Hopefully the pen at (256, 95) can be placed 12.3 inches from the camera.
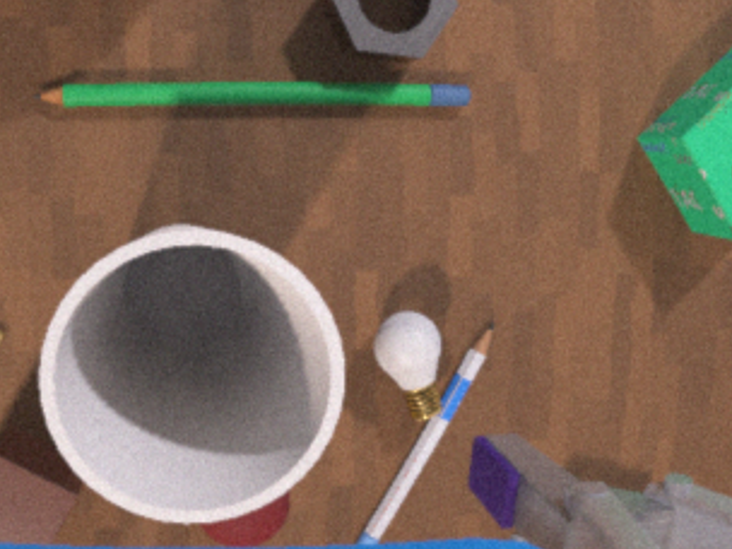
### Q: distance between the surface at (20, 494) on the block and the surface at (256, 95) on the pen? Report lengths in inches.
6 inches

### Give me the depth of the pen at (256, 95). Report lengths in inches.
10.9 inches

